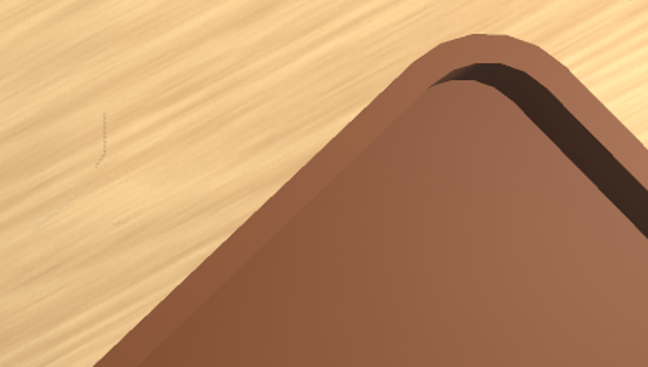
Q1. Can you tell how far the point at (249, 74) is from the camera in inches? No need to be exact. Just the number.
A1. 7

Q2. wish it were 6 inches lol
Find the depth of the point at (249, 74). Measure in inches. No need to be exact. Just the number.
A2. 7

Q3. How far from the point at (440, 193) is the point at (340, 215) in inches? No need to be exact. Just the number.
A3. 1

